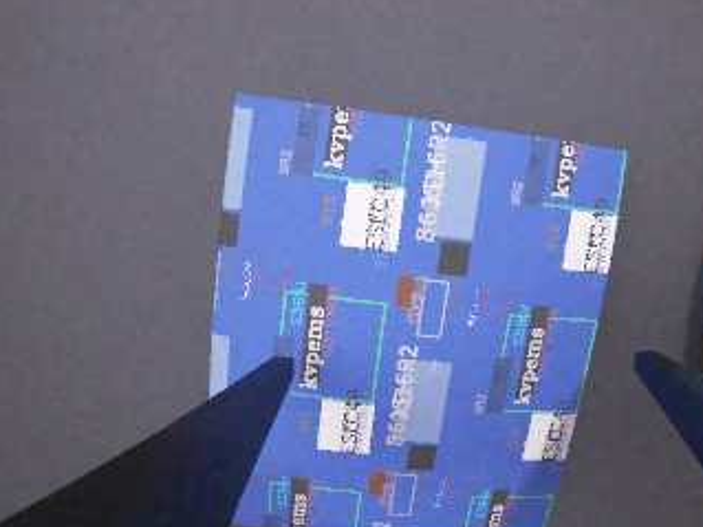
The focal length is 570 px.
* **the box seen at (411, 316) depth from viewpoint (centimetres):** 14
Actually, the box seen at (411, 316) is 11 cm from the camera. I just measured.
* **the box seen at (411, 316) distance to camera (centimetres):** 11
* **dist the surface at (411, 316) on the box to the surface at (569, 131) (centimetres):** 6
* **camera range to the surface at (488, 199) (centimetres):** 10
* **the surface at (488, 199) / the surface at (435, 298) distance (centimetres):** 2
